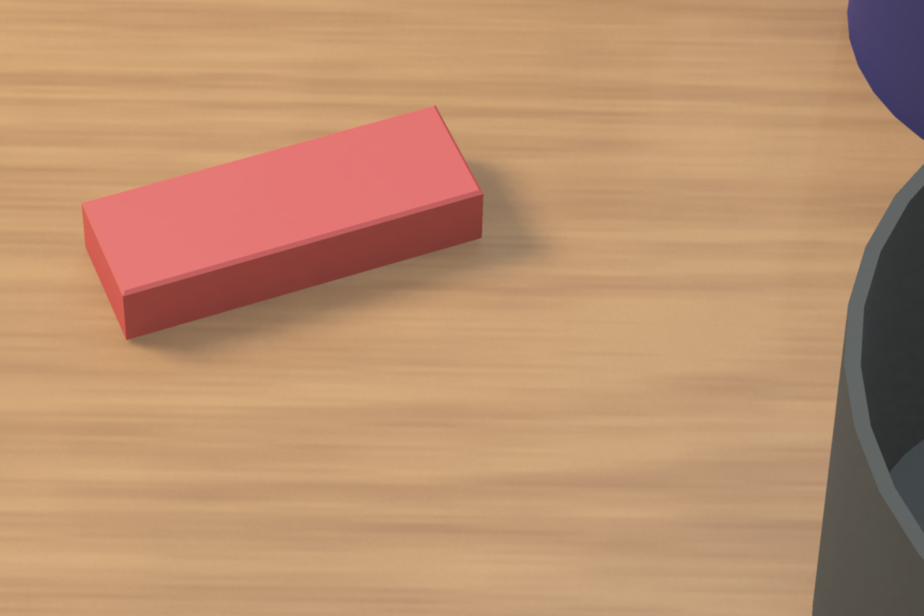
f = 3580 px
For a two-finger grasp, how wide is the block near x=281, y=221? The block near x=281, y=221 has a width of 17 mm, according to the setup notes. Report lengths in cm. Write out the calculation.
Actual size = 1.7 cm (given)
There's nothing to calculate: the width is 1.7 cm.
